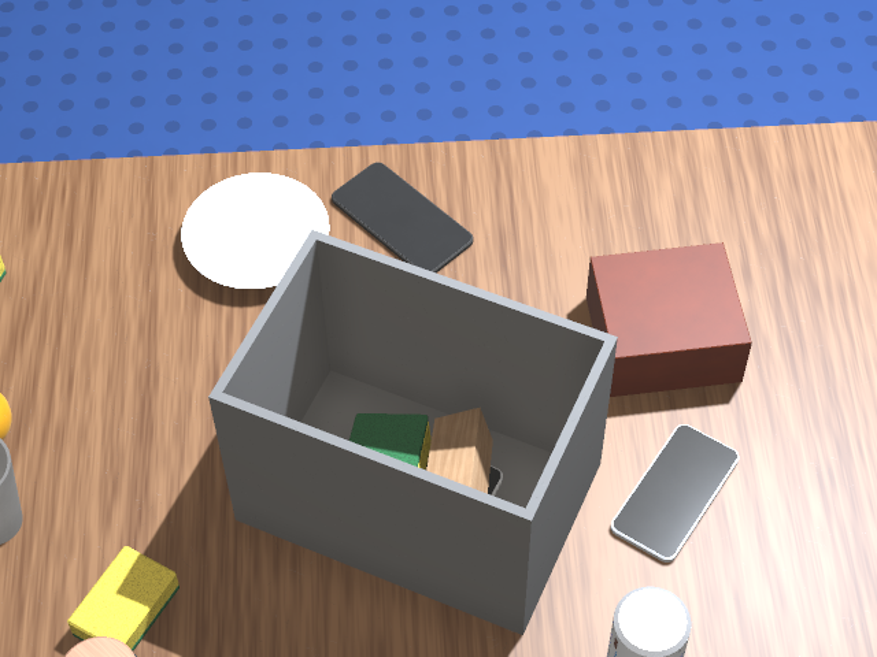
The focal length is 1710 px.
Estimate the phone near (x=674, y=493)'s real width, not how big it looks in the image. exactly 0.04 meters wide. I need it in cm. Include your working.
True size = 4.0 cm (from the question)
Answer: 4.0 cm
